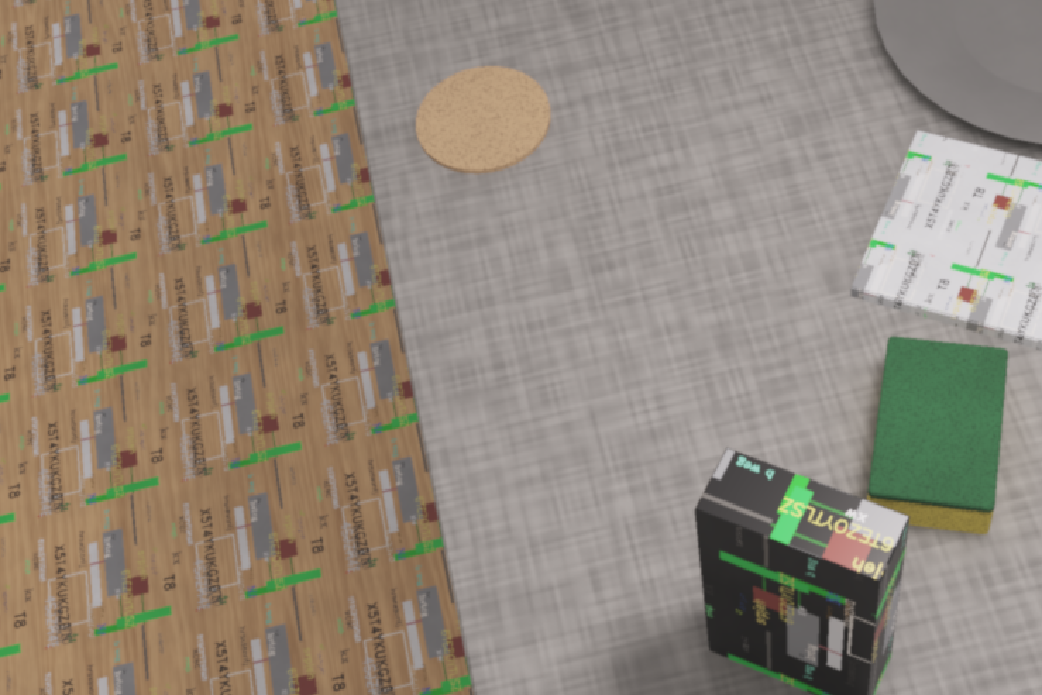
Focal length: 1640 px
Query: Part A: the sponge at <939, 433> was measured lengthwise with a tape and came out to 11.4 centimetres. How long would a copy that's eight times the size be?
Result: Going by the figure you gave, it's 91.2 centimetres.
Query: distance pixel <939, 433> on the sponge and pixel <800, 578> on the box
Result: Pixel <939, 433> on the sponge and pixel <800, 578> on the box are 19.8 centimetres apart.
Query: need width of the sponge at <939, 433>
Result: The width of the sponge at <939, 433> is 7.1 centimetres.
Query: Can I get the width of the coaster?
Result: Edge to edge, the coaster spans 9.5 centimetres.
